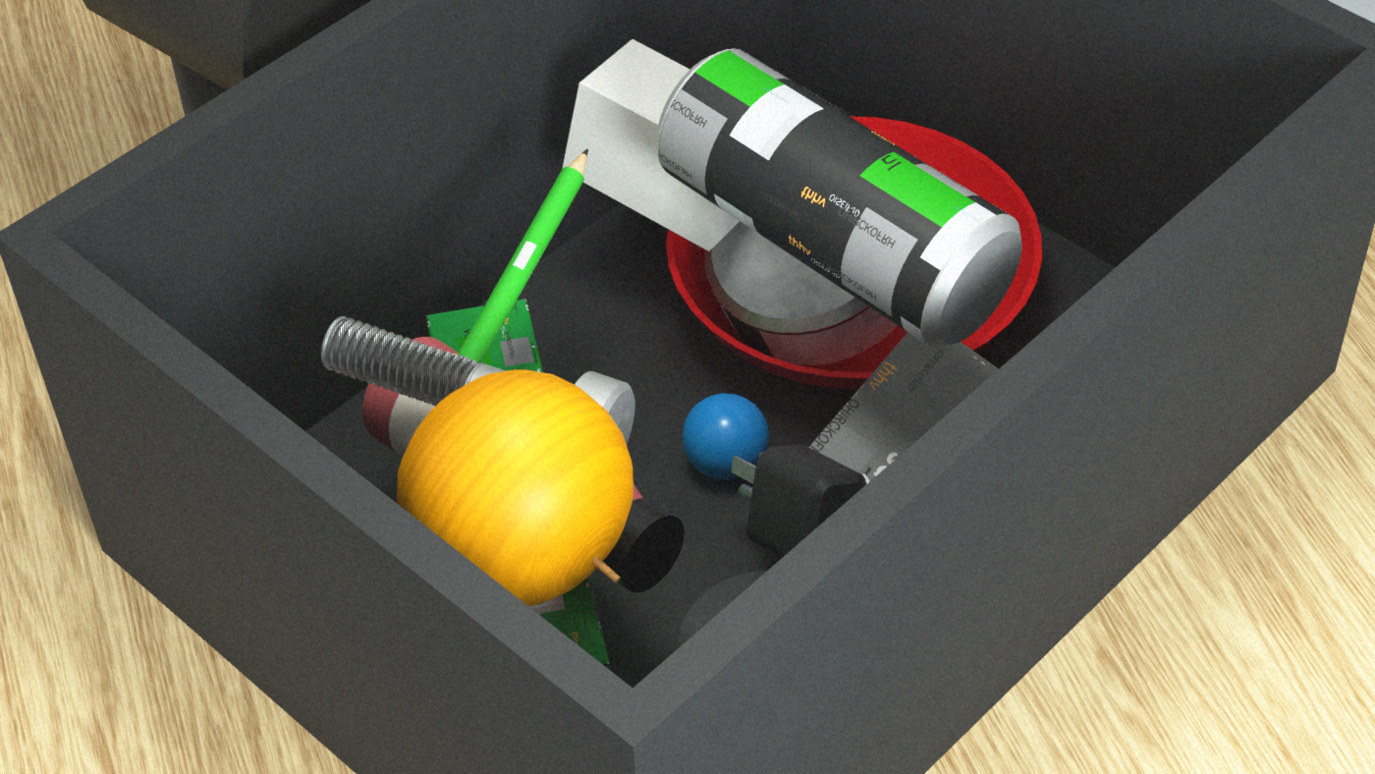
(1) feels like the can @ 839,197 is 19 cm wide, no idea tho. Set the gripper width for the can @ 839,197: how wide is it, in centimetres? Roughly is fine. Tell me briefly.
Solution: The physical width of the can @ 839,197 comes out to 5 cm.
